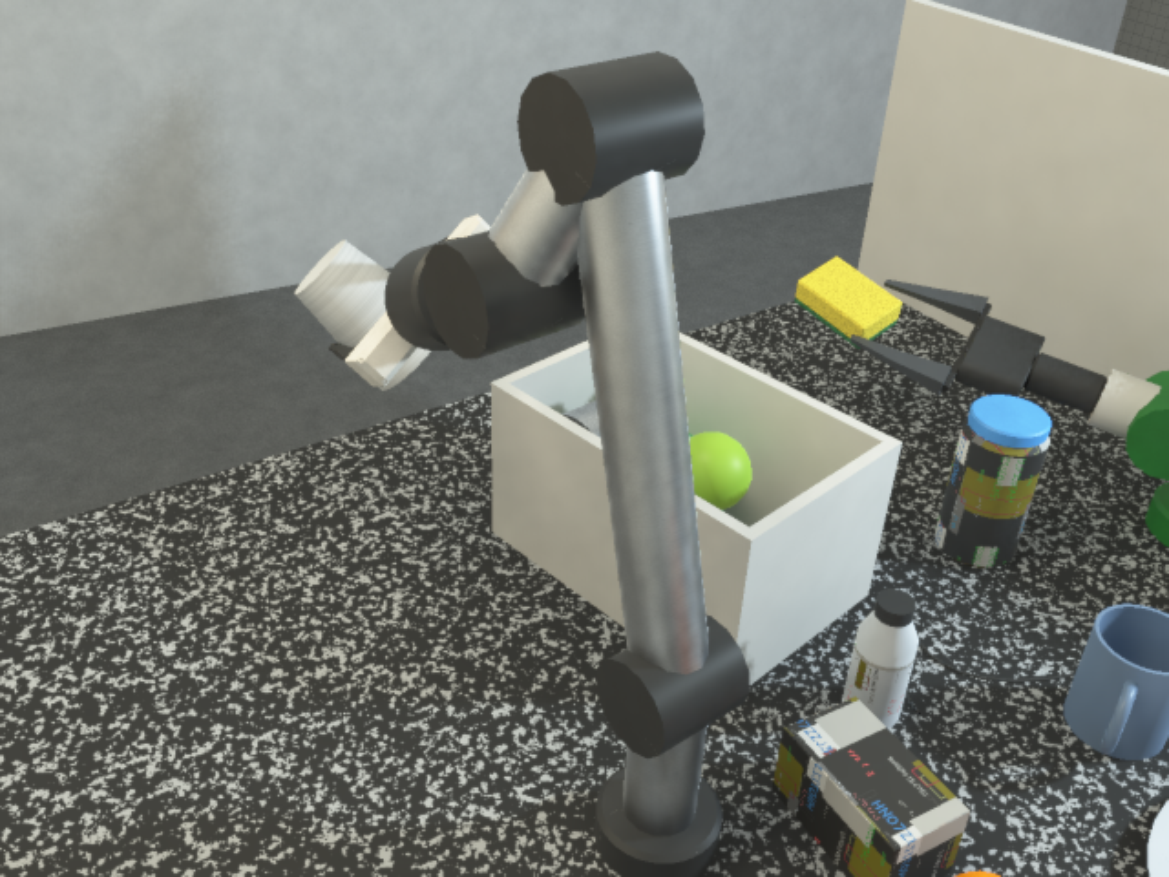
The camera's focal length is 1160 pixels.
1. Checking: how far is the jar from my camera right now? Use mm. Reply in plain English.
Measured from the camera, the jar is 1048 mm away.
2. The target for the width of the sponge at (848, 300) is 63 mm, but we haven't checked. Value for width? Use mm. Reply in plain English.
The width across the sponge at (848, 300) works out to 68 mm.
